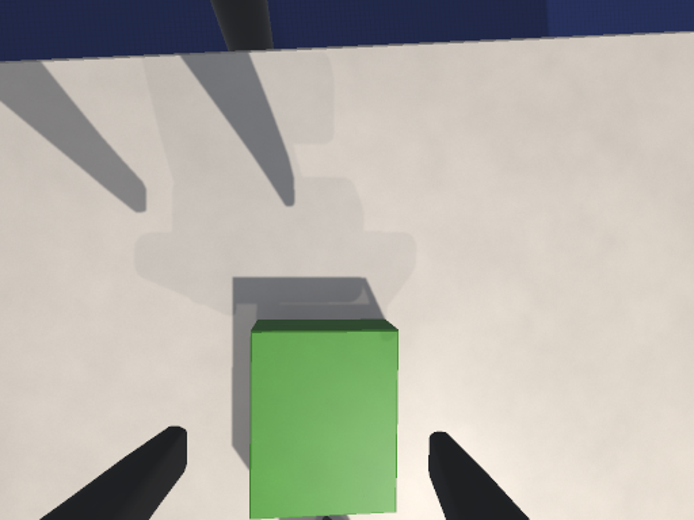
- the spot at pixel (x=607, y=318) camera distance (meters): 0.274
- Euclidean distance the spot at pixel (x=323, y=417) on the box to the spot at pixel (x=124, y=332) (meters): 0.118
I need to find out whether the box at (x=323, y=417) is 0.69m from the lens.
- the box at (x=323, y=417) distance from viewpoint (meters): 0.221
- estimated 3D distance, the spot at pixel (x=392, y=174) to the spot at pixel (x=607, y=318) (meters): 0.157
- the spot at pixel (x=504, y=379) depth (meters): 0.268
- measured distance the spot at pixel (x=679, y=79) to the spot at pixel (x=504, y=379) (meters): 0.211
